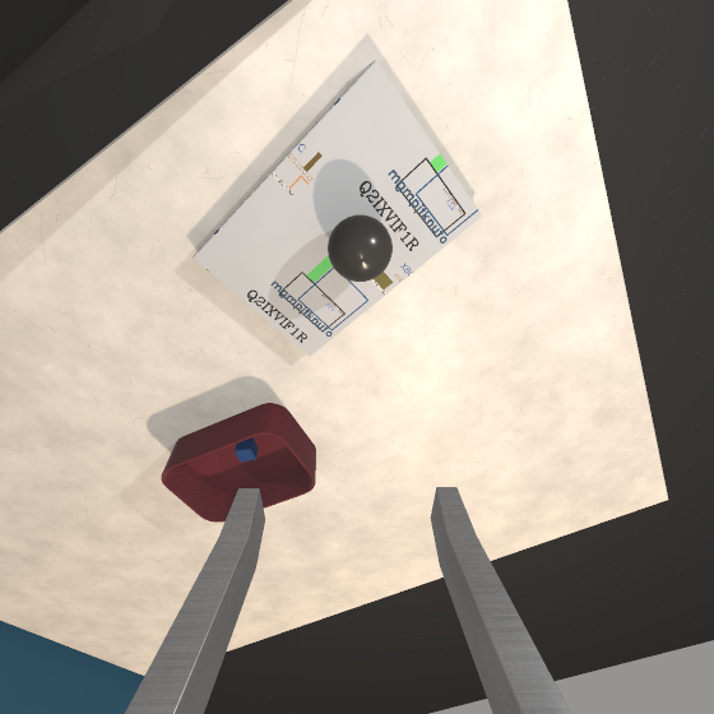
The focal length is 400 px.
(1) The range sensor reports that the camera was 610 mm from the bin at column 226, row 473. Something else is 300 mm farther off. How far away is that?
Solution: Going by the figure you gave, it's 910 mm.
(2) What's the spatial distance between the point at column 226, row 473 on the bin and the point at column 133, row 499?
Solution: It comes to 166 mm.
